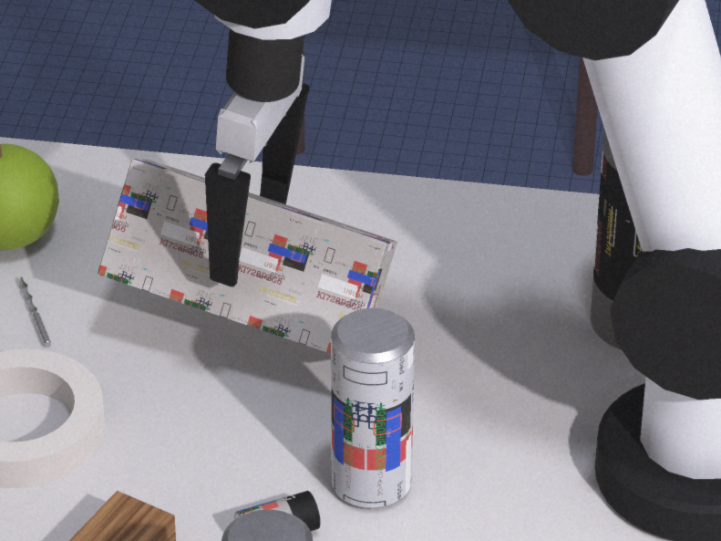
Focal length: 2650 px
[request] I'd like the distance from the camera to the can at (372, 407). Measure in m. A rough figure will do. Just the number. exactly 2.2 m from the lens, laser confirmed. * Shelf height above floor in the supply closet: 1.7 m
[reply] 2.2
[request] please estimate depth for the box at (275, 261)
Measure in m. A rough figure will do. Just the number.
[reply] 2.4
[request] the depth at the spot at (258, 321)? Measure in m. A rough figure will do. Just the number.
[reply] 2.4
